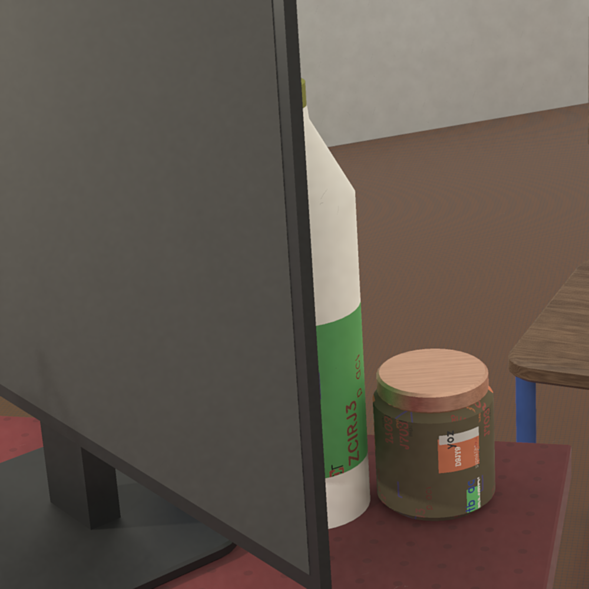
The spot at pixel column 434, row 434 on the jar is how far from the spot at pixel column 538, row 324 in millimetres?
1328 mm
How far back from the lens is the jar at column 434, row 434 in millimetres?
1176 mm
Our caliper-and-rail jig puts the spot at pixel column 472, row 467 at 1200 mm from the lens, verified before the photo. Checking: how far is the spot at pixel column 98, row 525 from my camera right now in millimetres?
1216 mm
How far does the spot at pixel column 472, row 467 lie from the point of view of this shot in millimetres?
1200 mm
